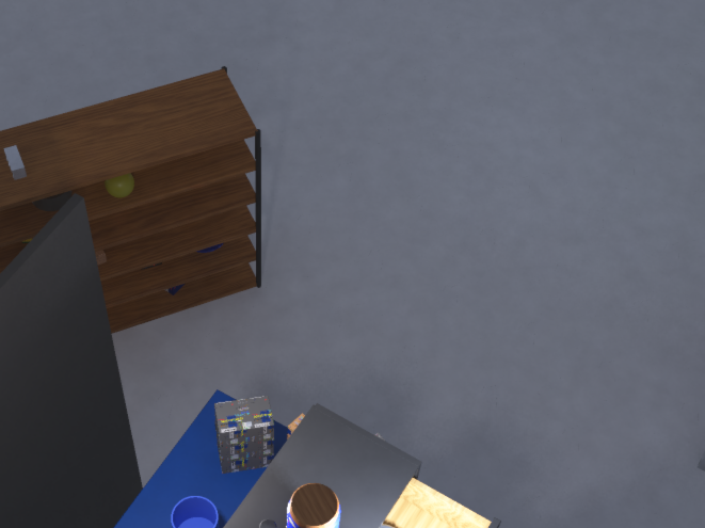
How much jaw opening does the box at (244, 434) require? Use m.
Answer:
0.11
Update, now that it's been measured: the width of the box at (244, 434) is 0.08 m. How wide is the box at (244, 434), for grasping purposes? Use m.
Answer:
0.08
